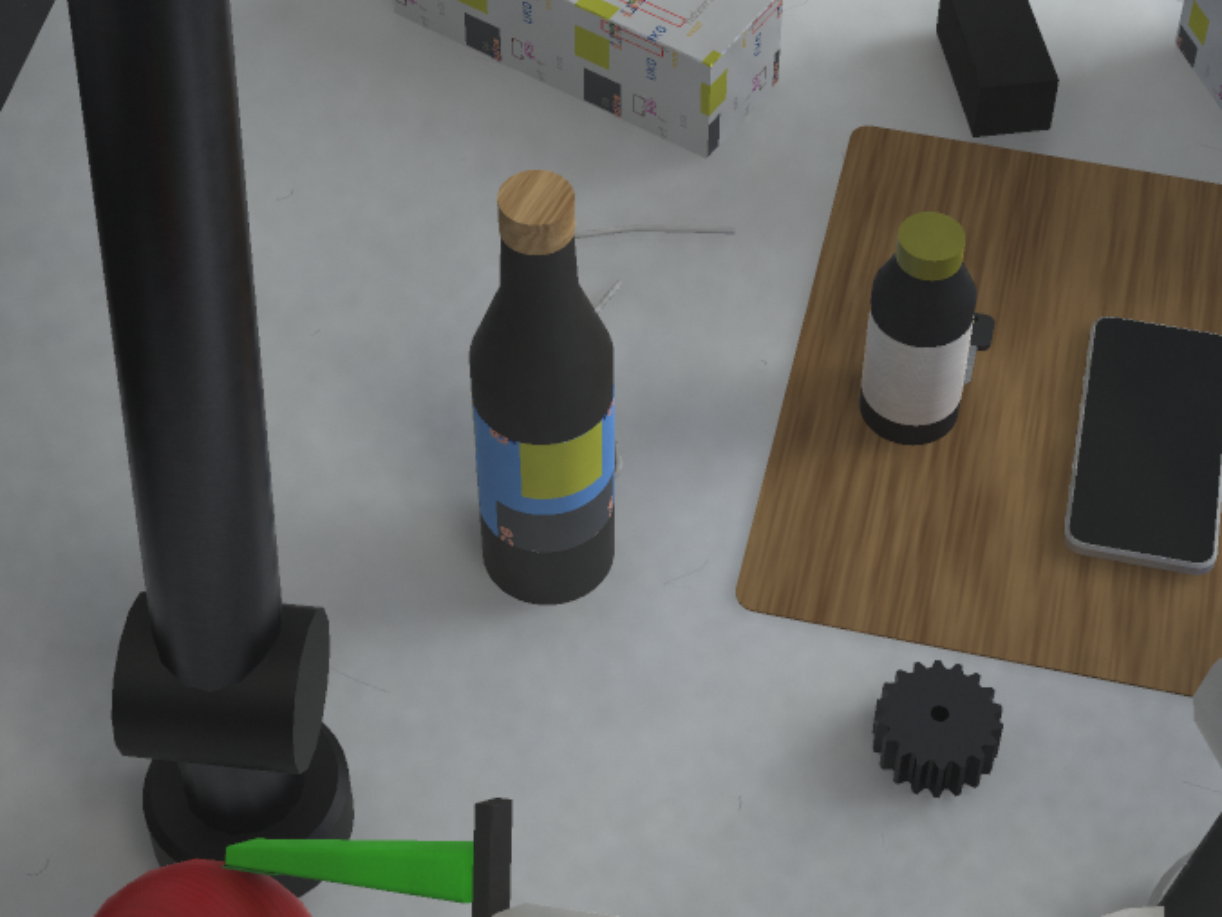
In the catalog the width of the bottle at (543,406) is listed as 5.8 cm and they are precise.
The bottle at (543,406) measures 5.8 cm across.
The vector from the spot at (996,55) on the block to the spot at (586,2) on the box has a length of 21.7 cm.
